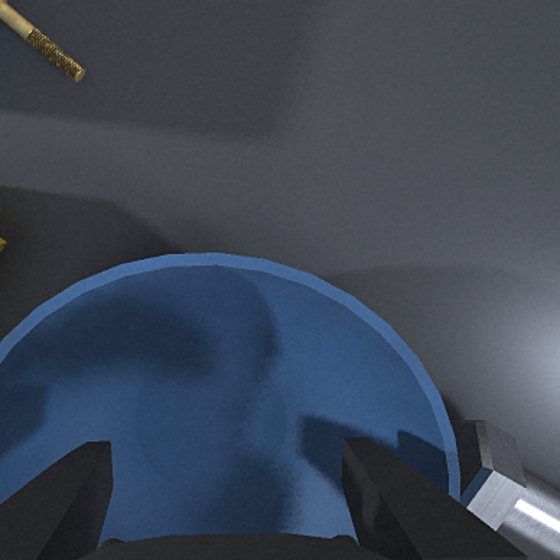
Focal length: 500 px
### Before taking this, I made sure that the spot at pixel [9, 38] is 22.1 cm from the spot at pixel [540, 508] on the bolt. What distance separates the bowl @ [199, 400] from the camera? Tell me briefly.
17.2 cm.

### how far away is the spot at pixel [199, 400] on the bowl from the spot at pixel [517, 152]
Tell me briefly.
Straight line: 13.3 cm.

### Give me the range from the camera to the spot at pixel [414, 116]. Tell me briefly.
Depth: 16.4 cm.

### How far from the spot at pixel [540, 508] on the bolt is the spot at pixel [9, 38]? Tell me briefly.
22.1 cm

